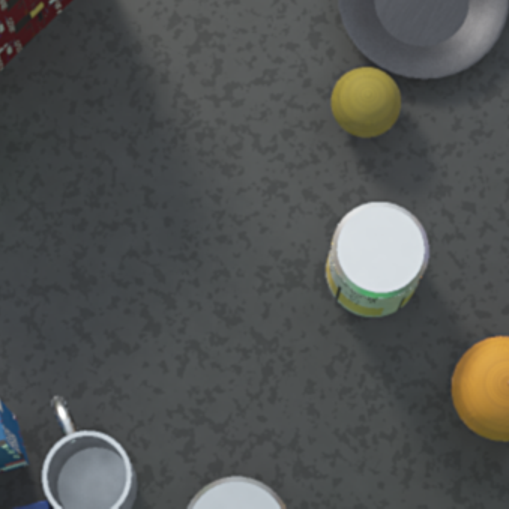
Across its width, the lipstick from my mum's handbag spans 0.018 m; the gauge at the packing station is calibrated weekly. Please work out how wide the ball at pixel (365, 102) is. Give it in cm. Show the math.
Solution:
Depth: about 180.6 cm
Edge pixels: (332, 102), (400, 102)
Span in the image = 400 - 332 = 68 px
Focal length: about 2250 px
Physical span = depth * span in the image / focal length = 180.6 * 68 / 2250 = 5.5 cm
